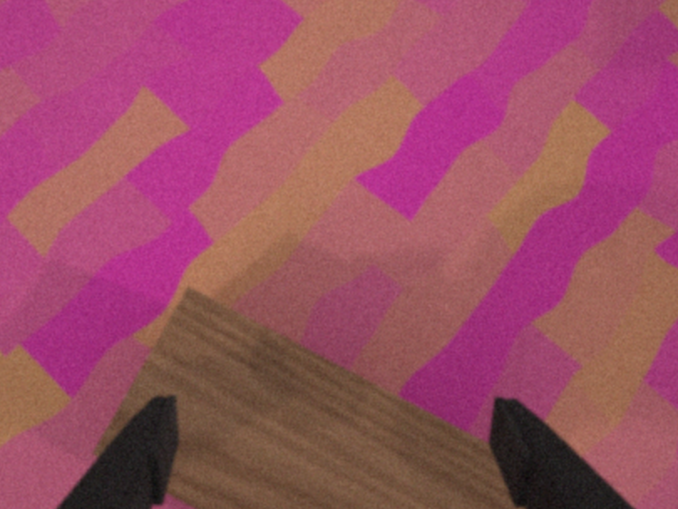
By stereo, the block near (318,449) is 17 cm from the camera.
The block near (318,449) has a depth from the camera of 17 cm.
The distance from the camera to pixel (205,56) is 24.1 cm.
